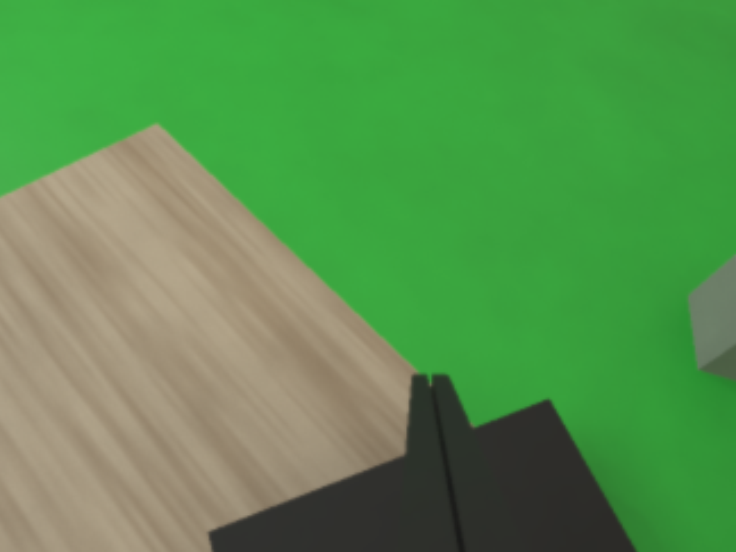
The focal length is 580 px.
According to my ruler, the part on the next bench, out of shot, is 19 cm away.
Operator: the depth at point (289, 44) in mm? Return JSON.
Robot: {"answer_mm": 288}
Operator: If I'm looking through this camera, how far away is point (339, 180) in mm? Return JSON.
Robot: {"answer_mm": 244}
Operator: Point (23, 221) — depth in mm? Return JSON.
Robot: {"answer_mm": 210}
